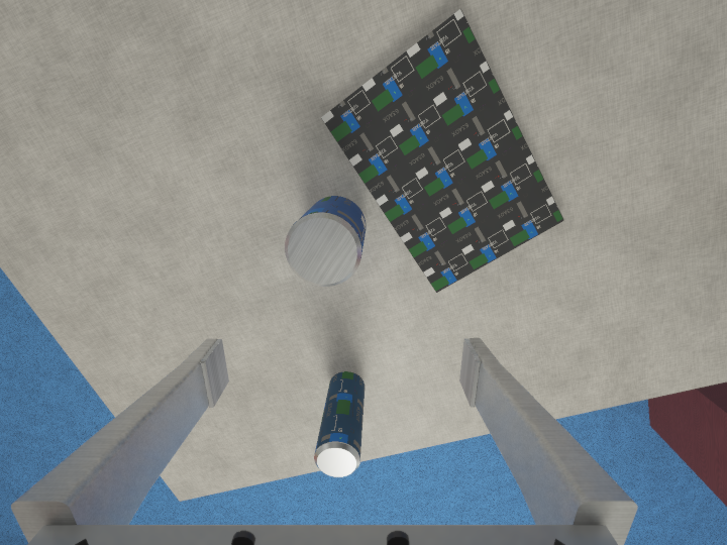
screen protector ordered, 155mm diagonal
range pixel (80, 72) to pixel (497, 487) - 1905mm.
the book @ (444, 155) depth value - 375mm.
